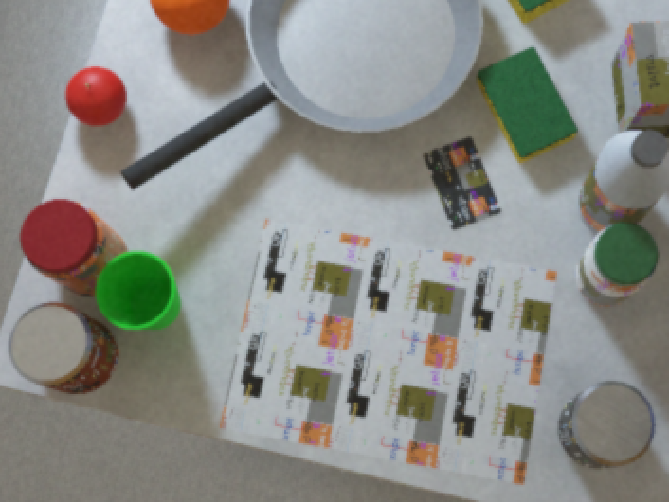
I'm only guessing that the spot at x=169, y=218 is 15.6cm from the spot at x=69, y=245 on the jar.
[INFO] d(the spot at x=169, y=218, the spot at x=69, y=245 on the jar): 15.4cm
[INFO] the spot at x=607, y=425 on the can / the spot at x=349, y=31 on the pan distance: 48.6cm
